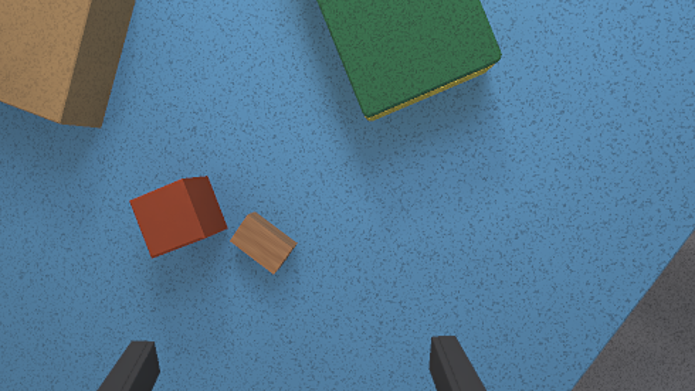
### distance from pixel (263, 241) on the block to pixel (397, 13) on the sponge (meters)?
About 0.143 metres.

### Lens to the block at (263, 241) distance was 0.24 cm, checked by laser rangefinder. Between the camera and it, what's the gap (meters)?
It looks closer to 0.24 metres, so I'd double-check that 0.24 cm.

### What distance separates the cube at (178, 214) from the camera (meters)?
About 0.221 metres.

